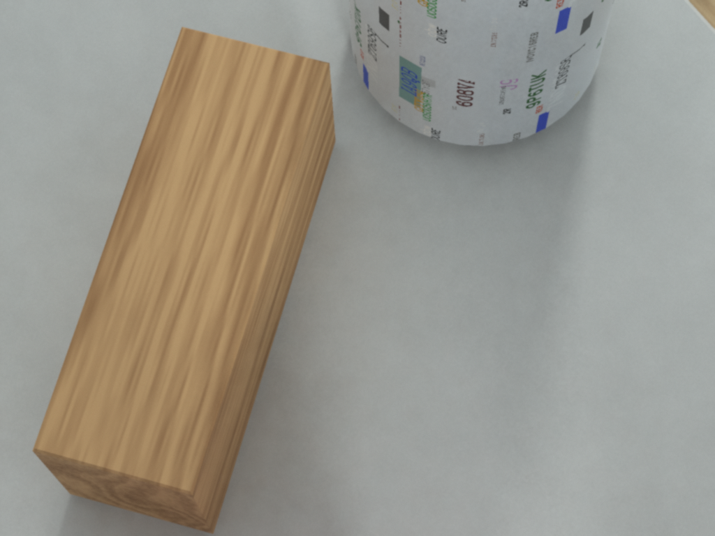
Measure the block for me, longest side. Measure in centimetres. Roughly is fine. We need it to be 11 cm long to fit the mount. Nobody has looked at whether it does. Approximately 13 cm
